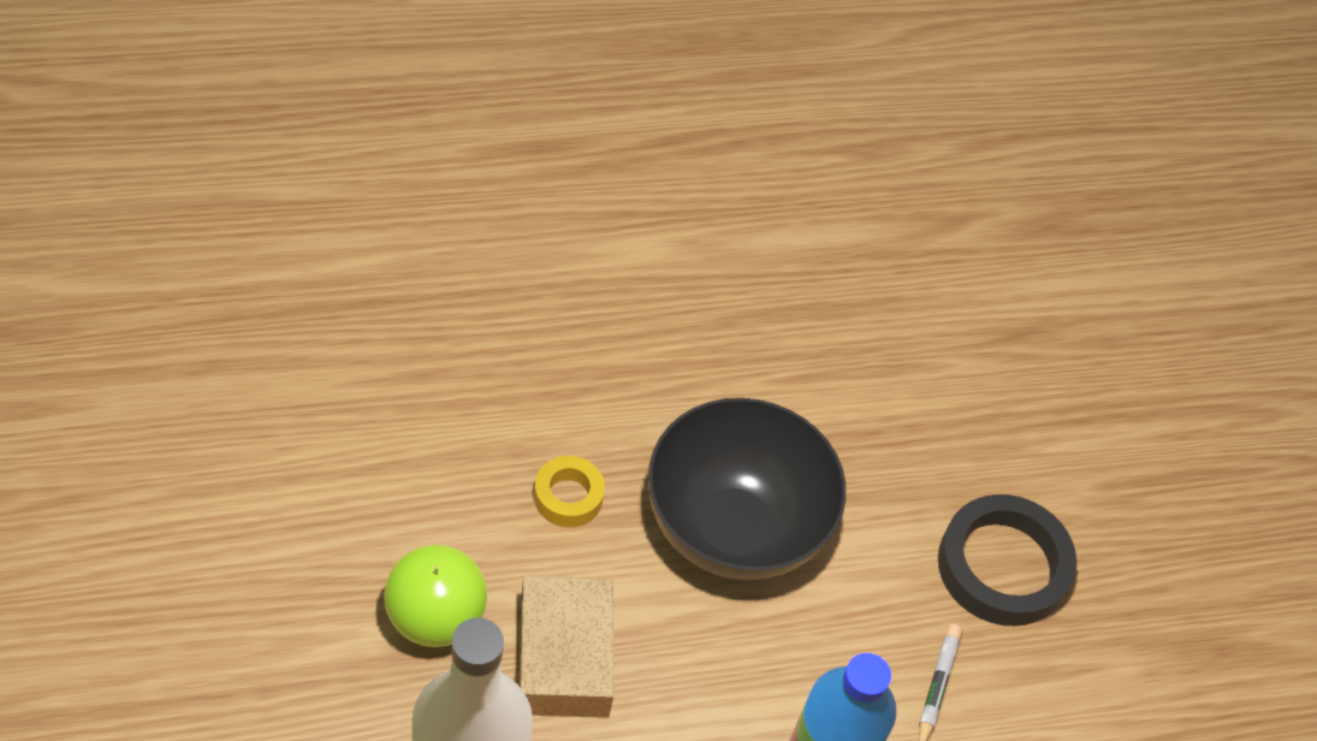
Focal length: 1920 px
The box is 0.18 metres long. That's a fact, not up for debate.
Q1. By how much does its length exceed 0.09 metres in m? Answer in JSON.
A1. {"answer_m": 0.09}

